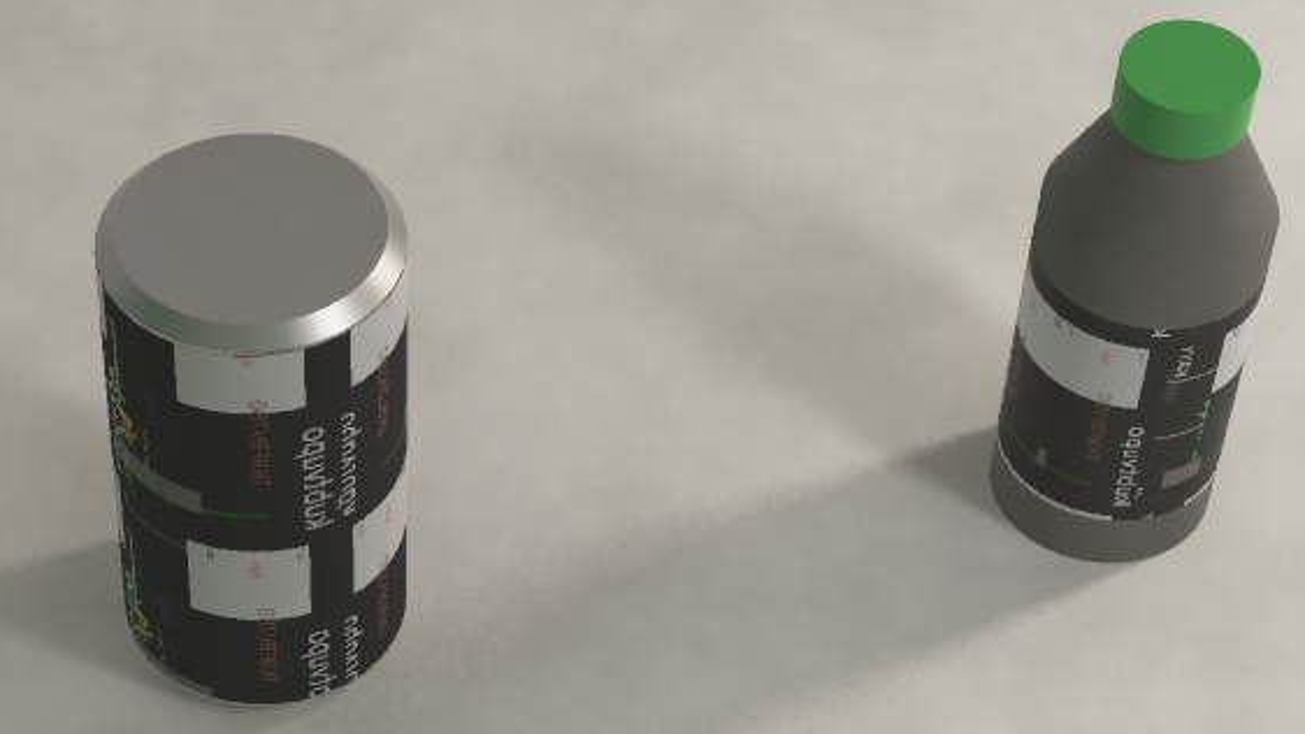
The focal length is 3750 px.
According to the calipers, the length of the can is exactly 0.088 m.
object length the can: 0.088 m
